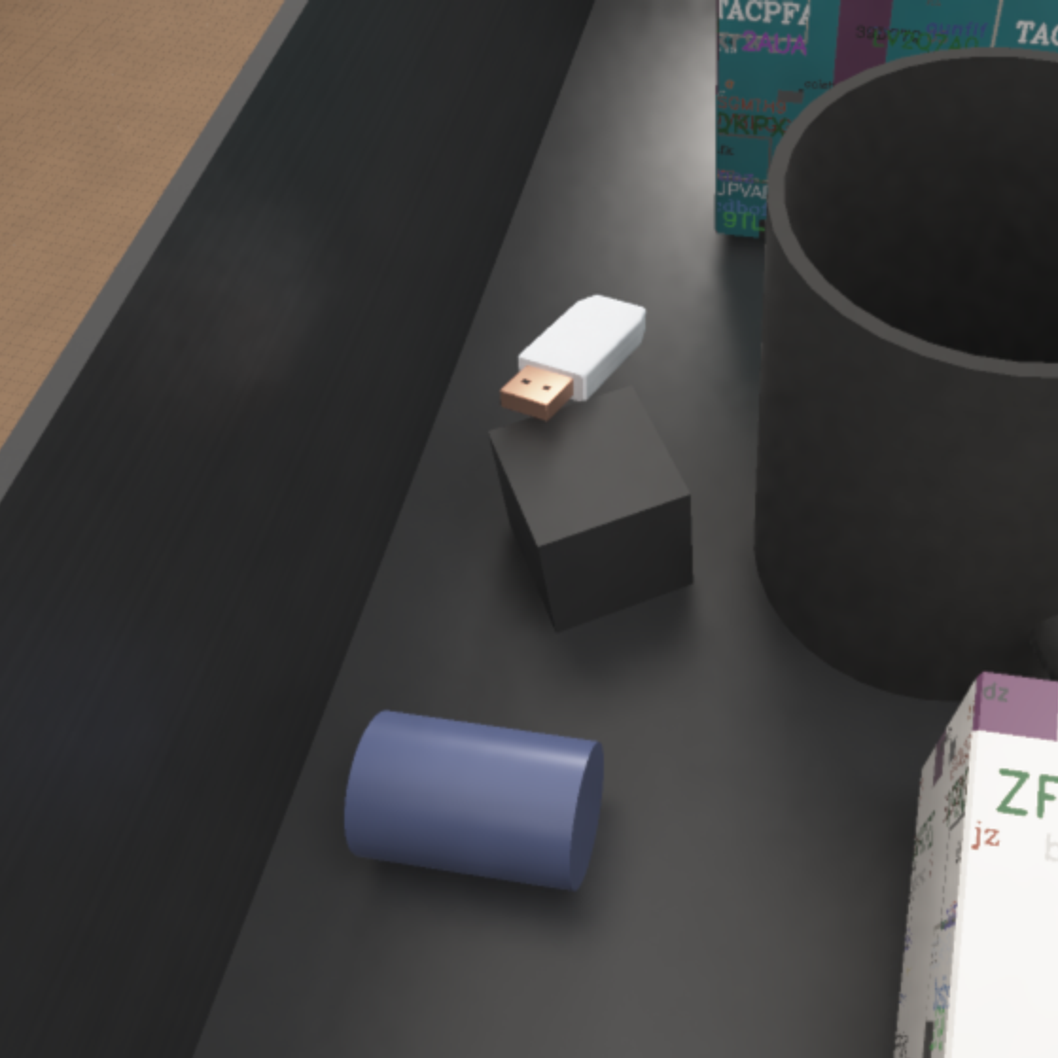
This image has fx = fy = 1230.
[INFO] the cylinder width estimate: 2.8 centimeters
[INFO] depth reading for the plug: 27.8 centimeters
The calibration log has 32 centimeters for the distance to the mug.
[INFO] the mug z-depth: 32 centimeters
